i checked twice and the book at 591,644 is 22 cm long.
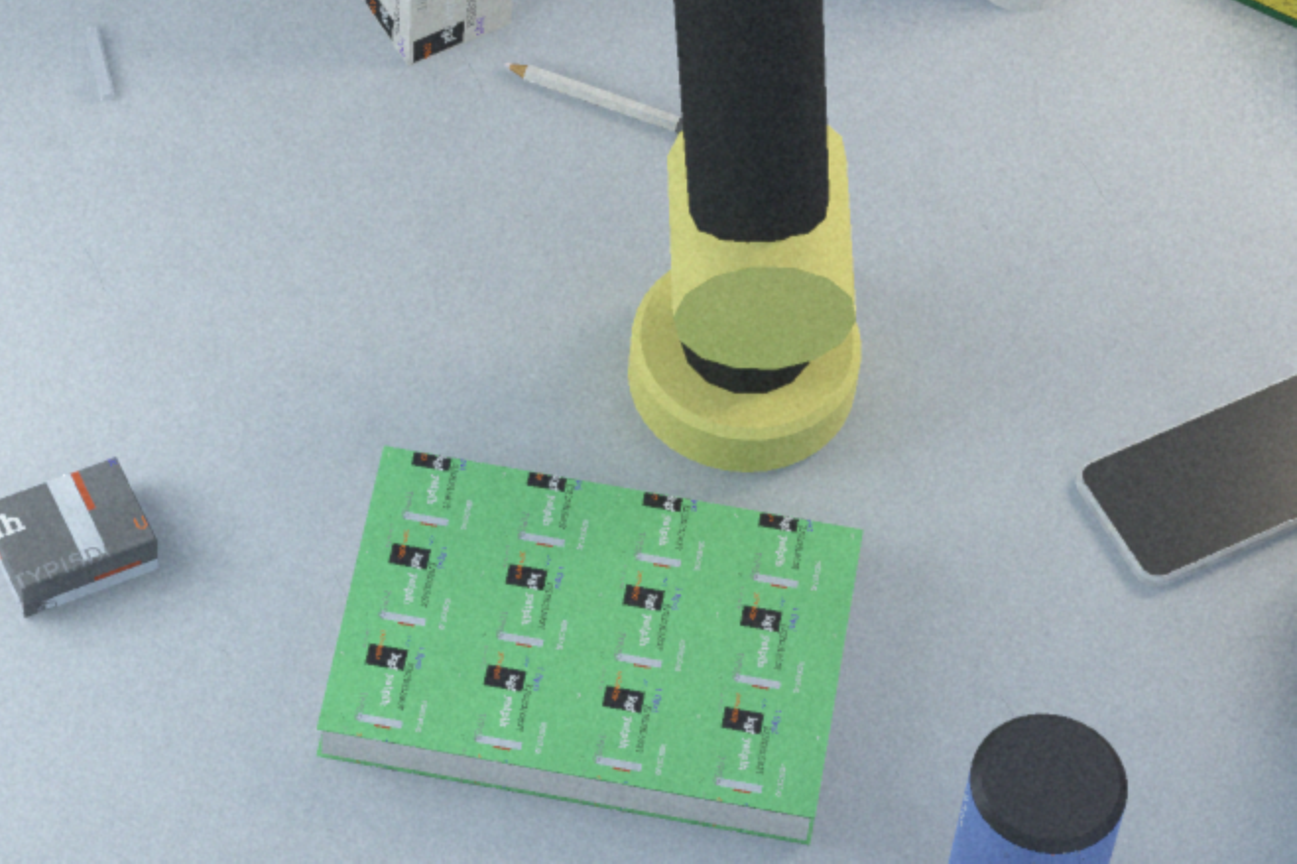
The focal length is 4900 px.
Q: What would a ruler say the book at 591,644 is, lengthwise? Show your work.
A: Real size = 22.0 cm (from the question)
So the length is 22.0 cm.
